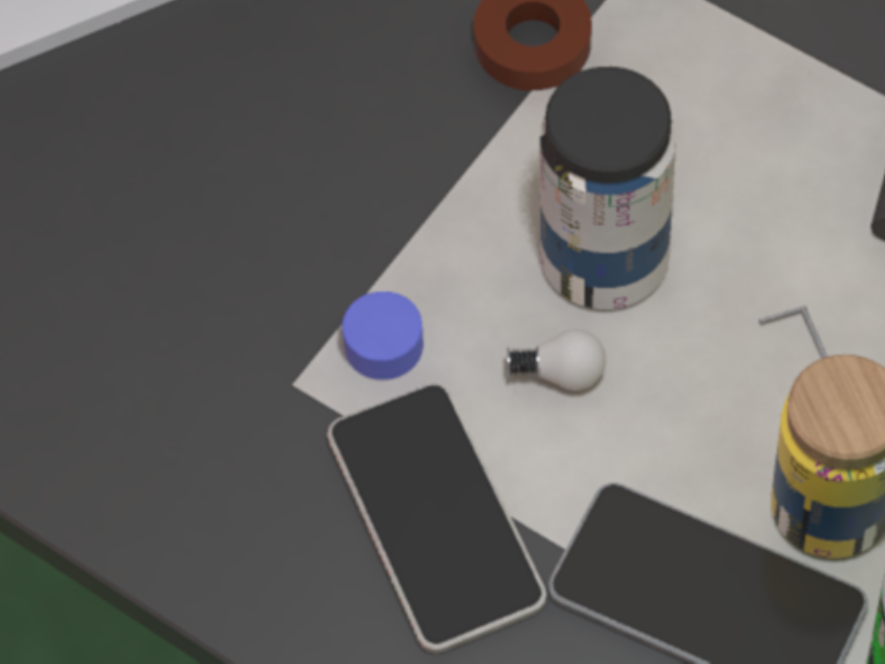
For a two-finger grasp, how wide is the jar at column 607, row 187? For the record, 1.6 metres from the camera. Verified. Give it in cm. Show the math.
Depth = 160.0 cm (your figure)
Edge pixels: (541, 187), (672, 187)
Size in the image = 672 - 541 = 131 px
Focal length ~ 3070 px
Actual size = depth * size in the image / focal length = 160.0 * 131 / 3070 = 6.8 cm
